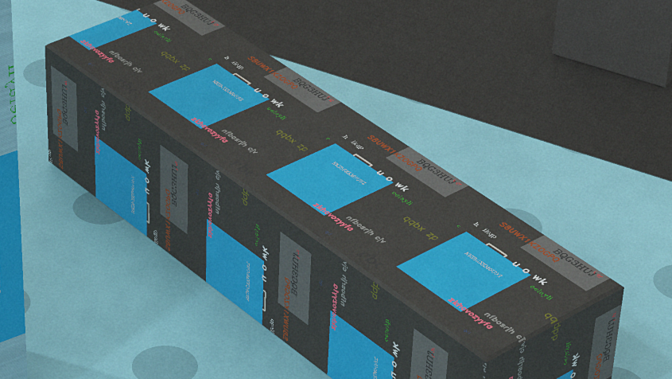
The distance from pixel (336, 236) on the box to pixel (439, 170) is 41 mm.
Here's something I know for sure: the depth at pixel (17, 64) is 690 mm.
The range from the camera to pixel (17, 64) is 690 mm.
